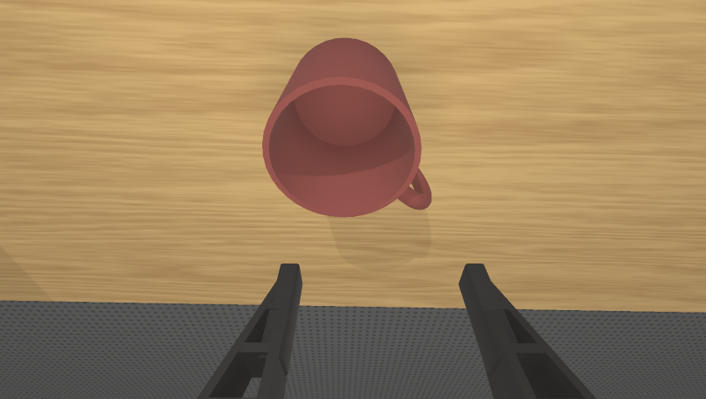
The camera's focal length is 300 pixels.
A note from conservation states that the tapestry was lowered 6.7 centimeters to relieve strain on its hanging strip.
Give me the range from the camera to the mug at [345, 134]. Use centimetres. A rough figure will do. 22 centimeters, roughly.
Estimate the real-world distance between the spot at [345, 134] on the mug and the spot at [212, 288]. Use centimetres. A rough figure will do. Roughly 24 centimeters.
